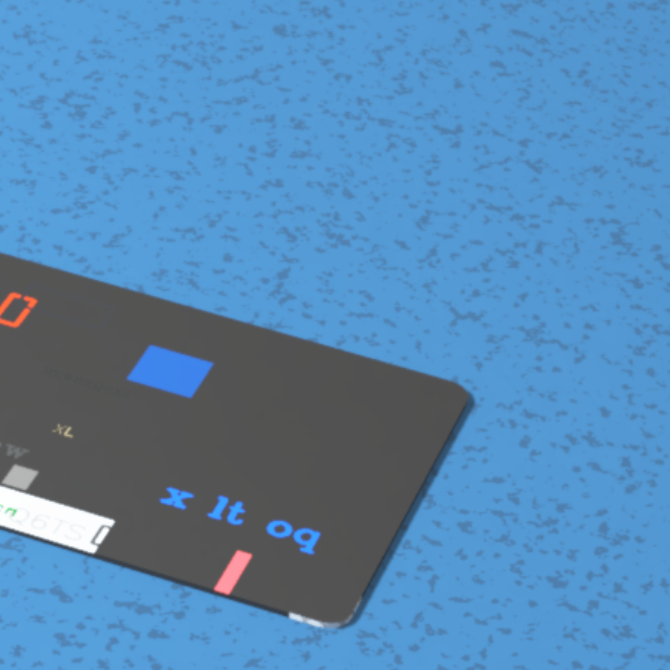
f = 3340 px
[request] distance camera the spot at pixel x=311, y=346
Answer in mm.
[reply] It's 444 millimetres away.
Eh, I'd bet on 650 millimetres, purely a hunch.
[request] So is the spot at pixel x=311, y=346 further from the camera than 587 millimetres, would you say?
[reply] no
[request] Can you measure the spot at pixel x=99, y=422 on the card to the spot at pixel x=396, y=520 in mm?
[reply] About 41 millimetres apart.
